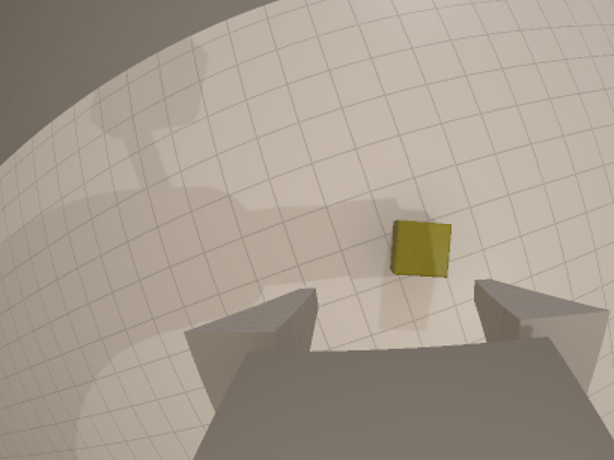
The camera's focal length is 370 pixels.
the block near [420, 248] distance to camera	0.194 metres
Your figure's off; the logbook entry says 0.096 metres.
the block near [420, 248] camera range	0.096 metres
